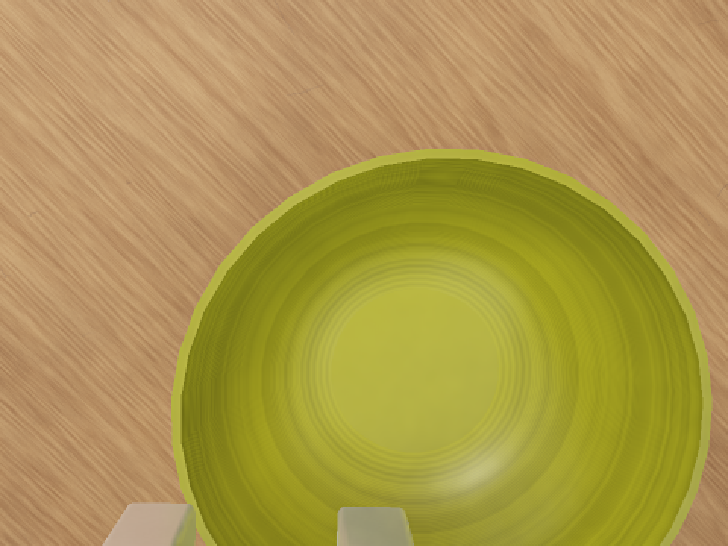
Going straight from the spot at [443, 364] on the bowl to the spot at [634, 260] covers 8.9 cm.
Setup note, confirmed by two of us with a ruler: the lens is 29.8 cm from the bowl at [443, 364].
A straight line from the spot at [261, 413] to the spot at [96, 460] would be 8.6 cm long.
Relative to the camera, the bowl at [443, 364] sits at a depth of 29.8 cm.
